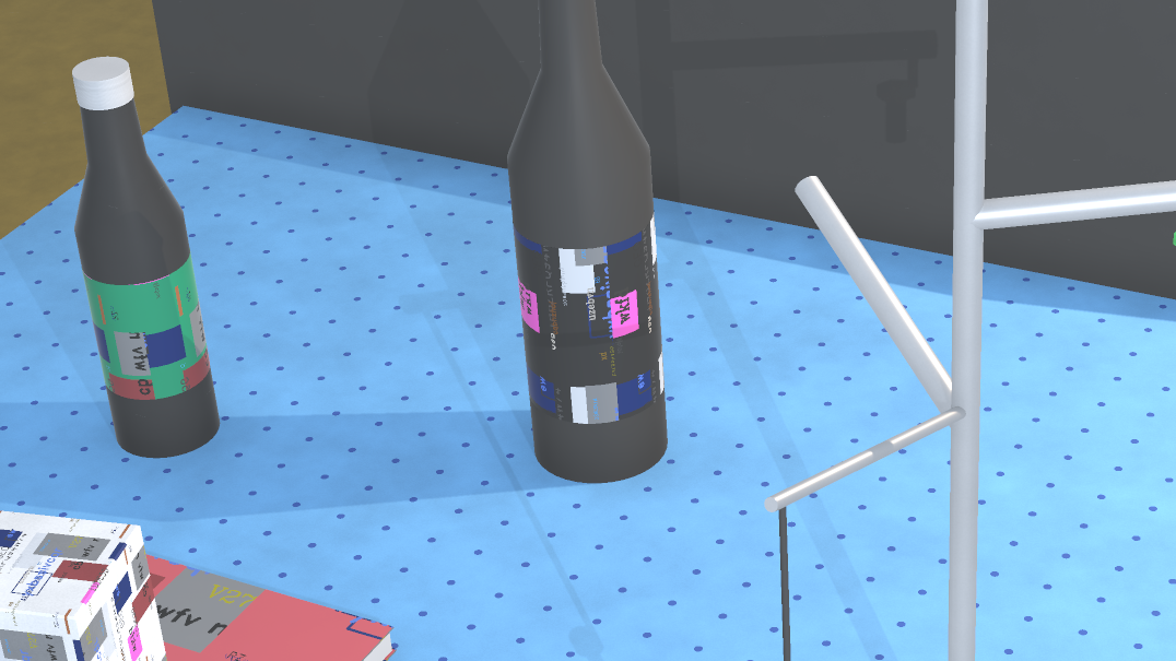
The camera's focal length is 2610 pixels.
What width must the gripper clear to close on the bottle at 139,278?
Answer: 0.06 metres
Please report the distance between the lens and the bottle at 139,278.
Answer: 1.43 metres
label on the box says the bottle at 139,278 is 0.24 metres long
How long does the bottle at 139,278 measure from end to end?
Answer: 0.24 metres
